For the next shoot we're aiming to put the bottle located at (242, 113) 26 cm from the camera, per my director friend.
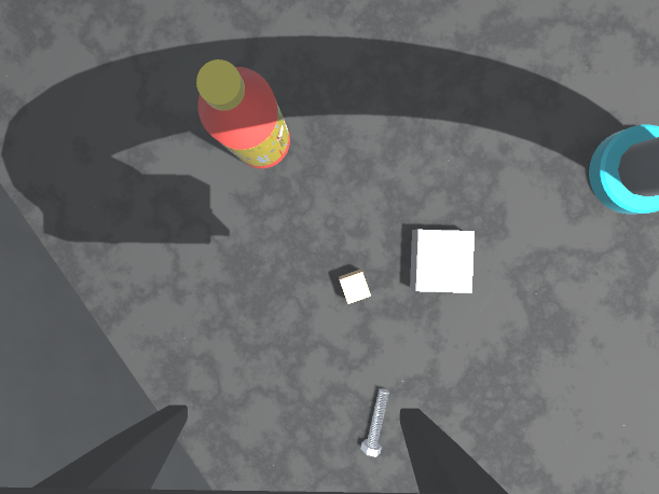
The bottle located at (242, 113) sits 28.8 cm from the camera.
